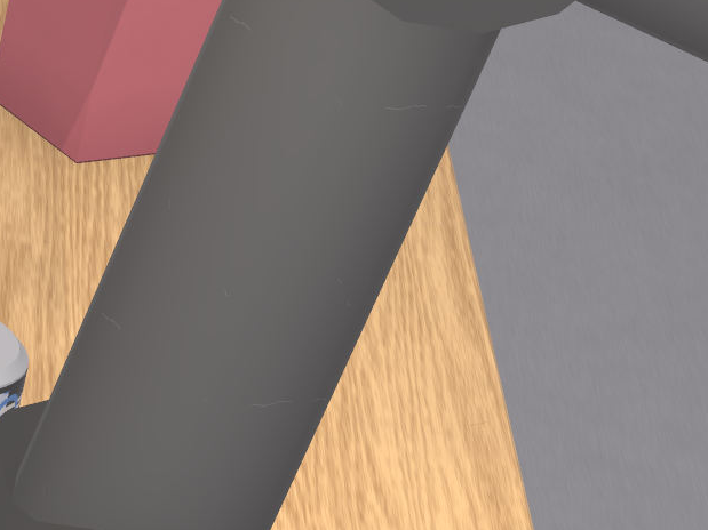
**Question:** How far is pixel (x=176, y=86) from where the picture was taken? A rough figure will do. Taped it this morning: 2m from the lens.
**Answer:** 2m

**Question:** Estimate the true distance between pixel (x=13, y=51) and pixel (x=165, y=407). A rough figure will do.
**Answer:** 0.7m

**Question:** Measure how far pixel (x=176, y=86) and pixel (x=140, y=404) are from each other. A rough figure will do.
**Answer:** 0.6m

